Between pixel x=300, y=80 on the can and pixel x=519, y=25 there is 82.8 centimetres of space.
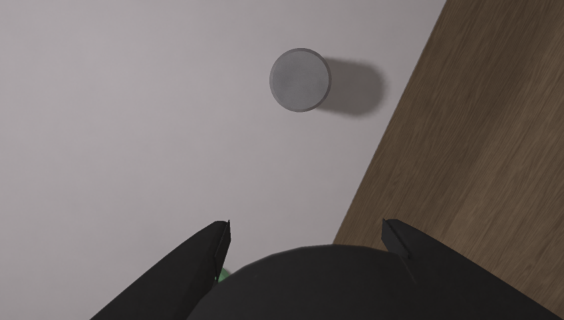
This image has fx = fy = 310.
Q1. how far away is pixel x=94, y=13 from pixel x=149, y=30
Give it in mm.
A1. 65

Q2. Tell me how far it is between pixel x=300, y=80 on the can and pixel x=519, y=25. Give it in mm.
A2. 828

